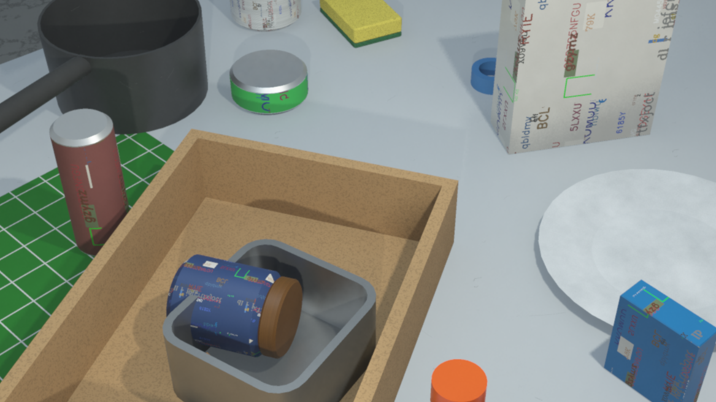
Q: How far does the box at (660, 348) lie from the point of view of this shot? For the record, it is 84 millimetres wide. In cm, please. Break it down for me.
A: Real size = 8.4 cm, as given
Edge pixels: (614, 320), (704, 378)
Size in the image = √((704 − 614)² + (378 − 320)²) = 107 px
Focal length ≈ 1050 px
Depth = focal length × real size ÷ size in the image = 1050 × 8.4 ÷ 107 = 82.4 cm
